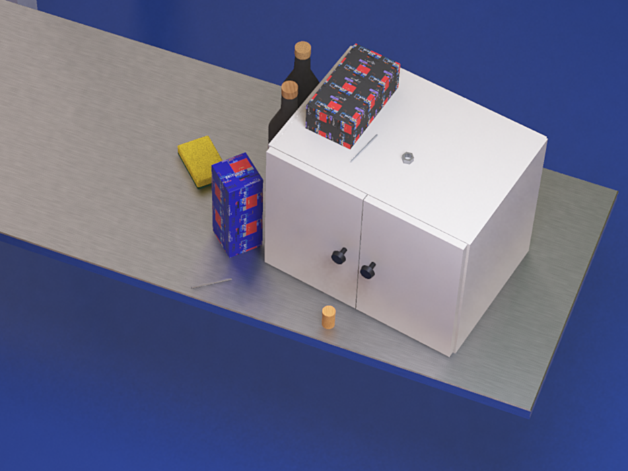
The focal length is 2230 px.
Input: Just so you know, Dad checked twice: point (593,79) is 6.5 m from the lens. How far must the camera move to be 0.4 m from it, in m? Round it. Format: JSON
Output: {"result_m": 6.1}
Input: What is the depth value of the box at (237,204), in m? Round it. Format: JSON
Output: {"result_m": 4.9}
